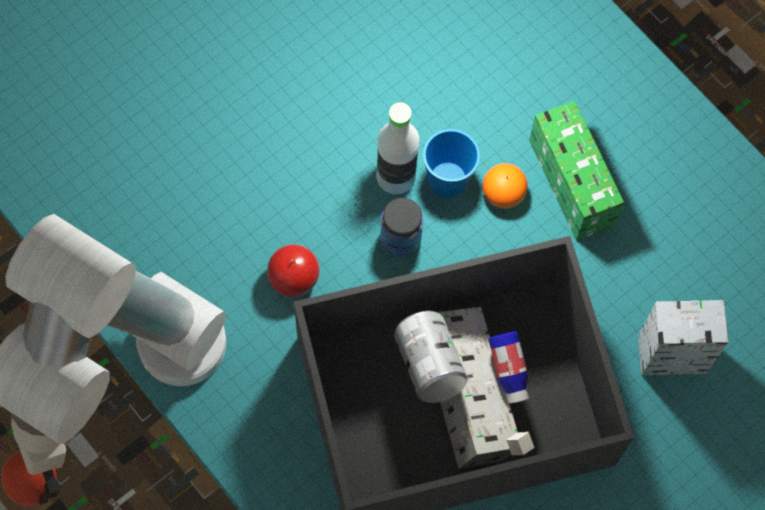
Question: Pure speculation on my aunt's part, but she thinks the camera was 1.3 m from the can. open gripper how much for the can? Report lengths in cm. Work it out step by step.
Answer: Depth ≈ 232.7 cm
Edge pixels: (407, 366), (454, 347)
Size in the image = √((454 − 407)² + (366 − 347)²) = 51 px
Focal length ≈ 1680 px
Actual size = depth × size in the image ÷ focal length = 232.7 × 51 ÷ 1680 = 7.1 cm
